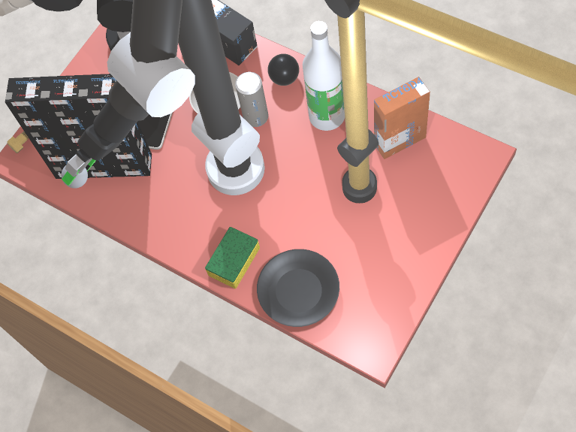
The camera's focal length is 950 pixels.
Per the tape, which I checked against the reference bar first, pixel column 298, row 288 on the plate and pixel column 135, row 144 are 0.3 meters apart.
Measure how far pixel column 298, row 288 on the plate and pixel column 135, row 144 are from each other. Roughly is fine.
0.3 meters

